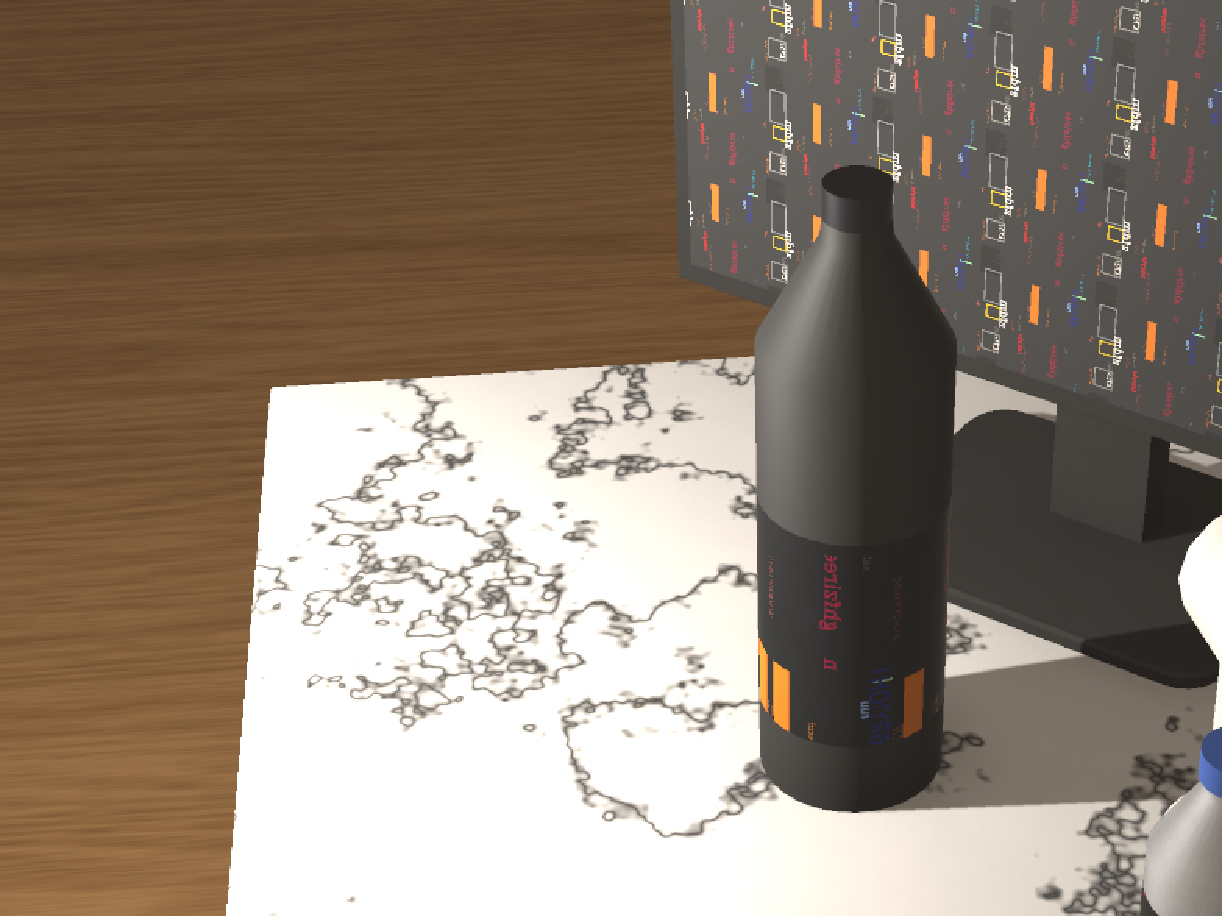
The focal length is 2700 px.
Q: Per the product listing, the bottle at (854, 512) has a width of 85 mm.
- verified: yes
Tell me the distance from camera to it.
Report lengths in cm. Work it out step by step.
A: Physical size: about 8.5 cm, as given
Edges: (757, 489), (951, 489)
Apparent size = 951 - 757 = 194 px
Depth = focal length * physical size / apparent size = 2700 * 8.5 / 194 = 118.3 cm
